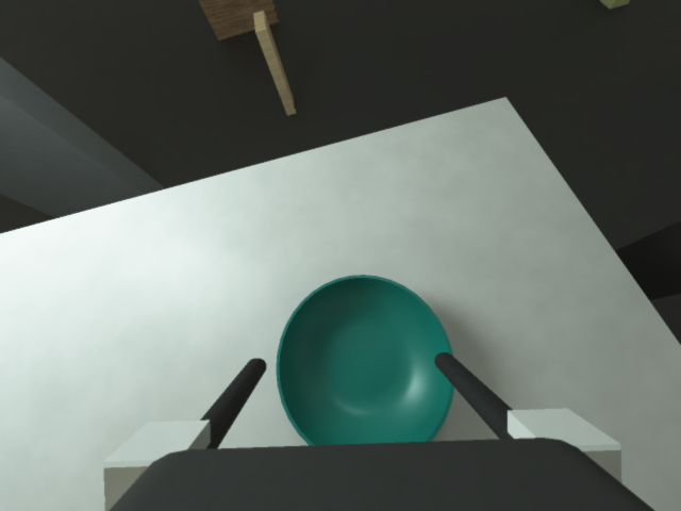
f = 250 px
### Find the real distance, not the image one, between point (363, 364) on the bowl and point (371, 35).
about 190.5 centimetres

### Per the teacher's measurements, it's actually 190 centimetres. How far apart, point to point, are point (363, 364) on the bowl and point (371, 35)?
190 centimetres

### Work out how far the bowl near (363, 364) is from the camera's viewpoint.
about 25.3 centimetres

